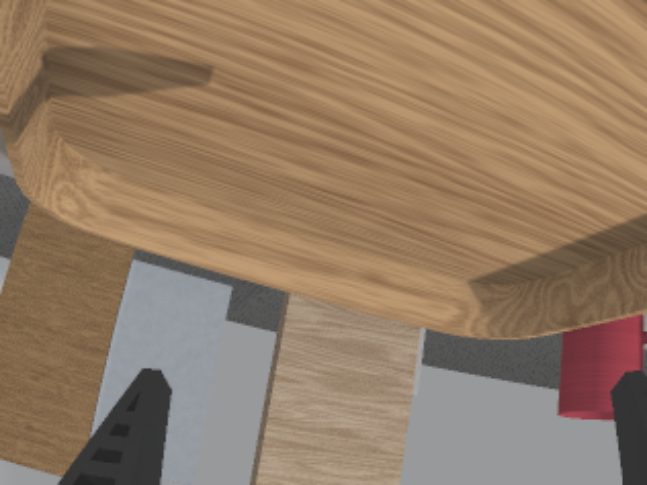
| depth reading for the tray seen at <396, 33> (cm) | 17.4 |
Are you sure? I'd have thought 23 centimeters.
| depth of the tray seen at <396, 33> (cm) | 17.4 |
